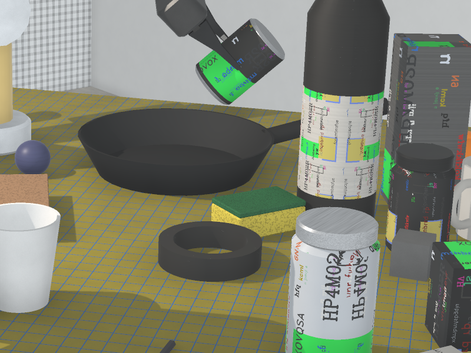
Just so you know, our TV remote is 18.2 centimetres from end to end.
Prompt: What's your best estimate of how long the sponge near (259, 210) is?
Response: approximately 9.9 centimetres

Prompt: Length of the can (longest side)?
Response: approximately 12 centimetres

